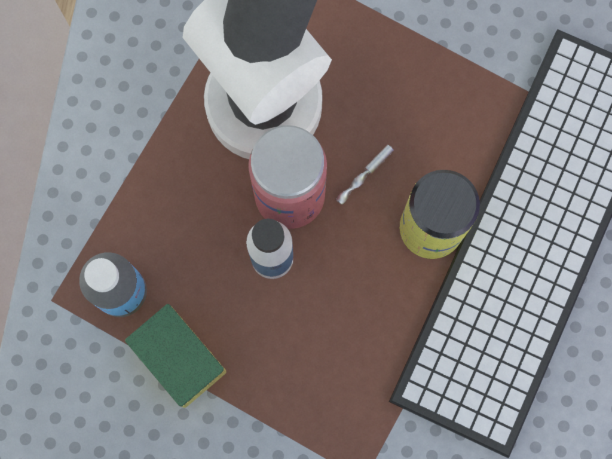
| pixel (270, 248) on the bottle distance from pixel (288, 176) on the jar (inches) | 2.7 |
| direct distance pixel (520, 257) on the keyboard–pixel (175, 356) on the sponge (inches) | 14.3 |
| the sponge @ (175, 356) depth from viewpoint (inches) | 43.4 |
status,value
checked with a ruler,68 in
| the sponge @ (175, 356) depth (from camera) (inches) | 68 |
